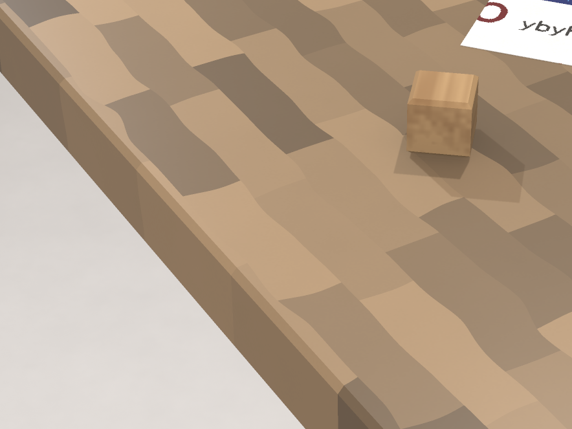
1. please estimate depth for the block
~526 mm
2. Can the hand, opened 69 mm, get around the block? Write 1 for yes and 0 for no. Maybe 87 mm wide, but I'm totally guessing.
1
